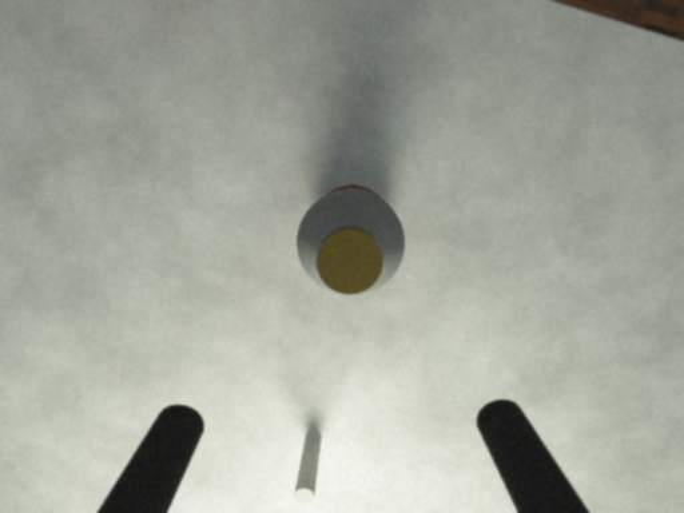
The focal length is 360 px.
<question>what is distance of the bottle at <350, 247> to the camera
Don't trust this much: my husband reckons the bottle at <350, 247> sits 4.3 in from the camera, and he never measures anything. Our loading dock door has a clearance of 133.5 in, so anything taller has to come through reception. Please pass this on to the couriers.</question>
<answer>6.3 in</answer>
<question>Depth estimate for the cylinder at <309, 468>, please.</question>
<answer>11.8 in</answer>
